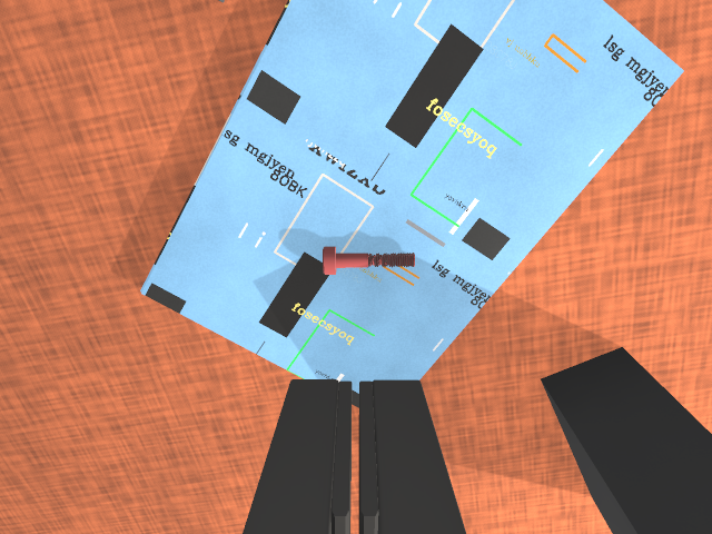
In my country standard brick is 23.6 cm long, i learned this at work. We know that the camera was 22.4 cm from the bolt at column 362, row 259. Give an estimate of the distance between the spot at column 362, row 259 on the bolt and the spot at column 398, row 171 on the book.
4.8 cm
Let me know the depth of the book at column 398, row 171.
21.8 cm
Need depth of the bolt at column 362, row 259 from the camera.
22.4 cm
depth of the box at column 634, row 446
21.3 cm
